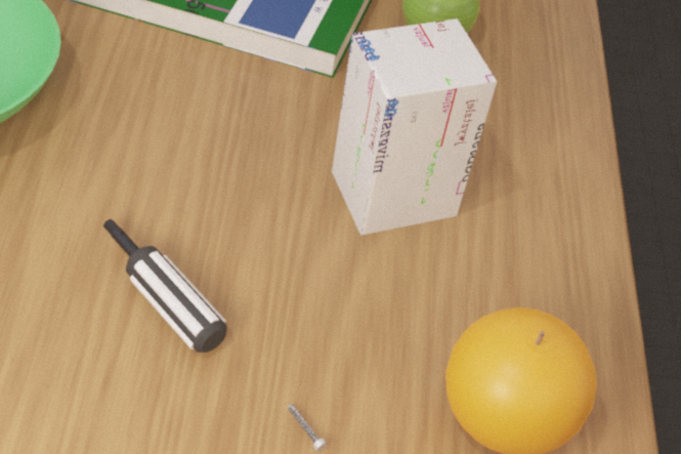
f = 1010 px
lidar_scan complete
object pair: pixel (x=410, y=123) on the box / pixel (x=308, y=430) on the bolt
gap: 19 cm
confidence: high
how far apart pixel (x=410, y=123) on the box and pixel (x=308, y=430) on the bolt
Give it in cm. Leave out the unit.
19

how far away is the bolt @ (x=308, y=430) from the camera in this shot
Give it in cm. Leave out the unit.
57.2

